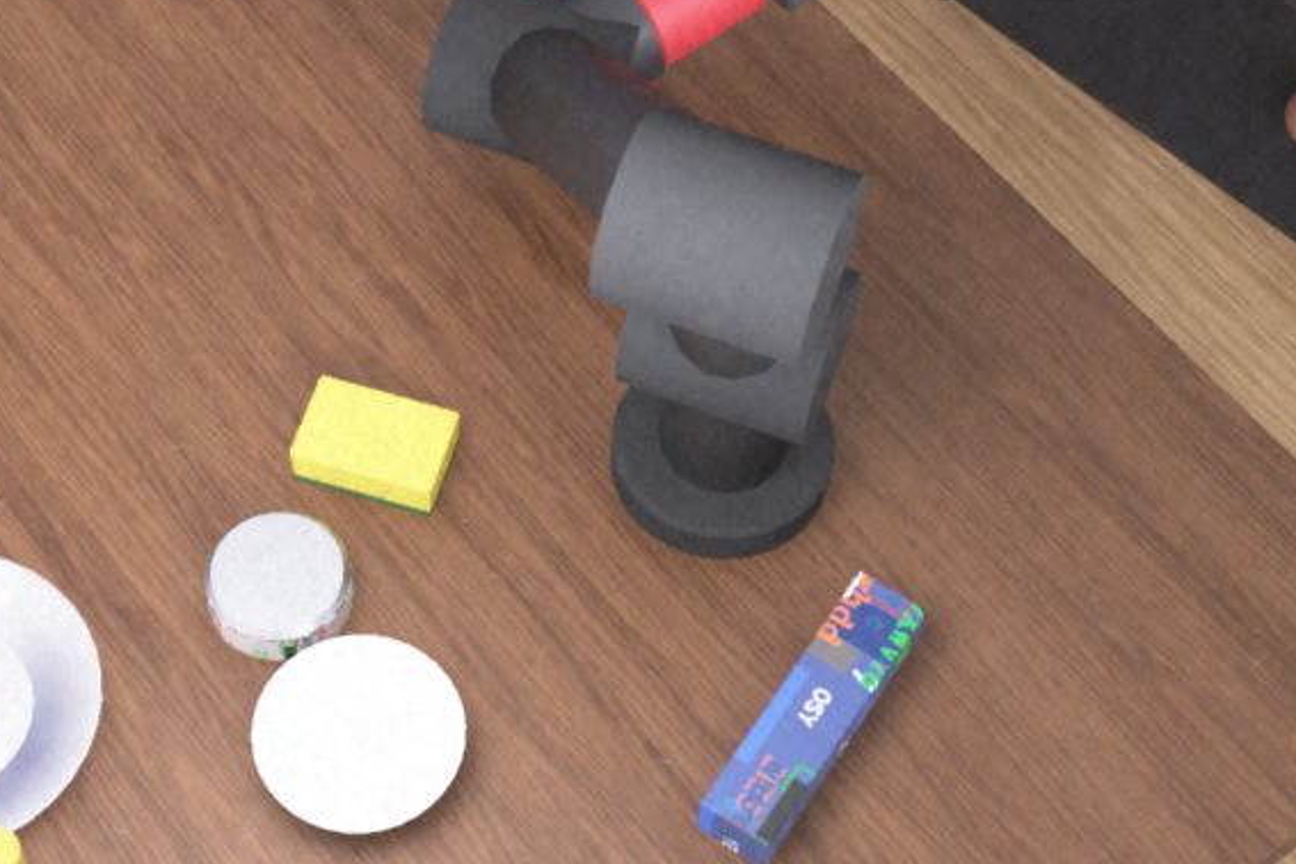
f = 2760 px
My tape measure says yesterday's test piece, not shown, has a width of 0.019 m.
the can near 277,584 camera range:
1.59 m
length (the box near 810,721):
0.18 m
